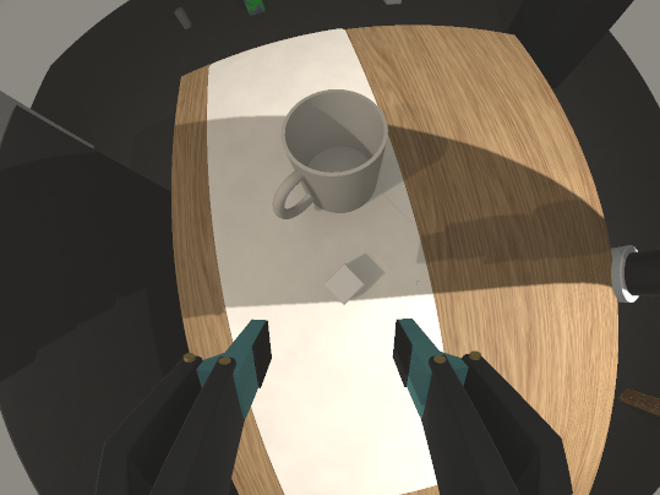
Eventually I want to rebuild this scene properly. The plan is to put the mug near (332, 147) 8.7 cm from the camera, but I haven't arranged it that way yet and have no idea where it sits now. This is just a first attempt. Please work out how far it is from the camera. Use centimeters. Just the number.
28.9
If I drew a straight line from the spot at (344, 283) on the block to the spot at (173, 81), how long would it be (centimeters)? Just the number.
206.6
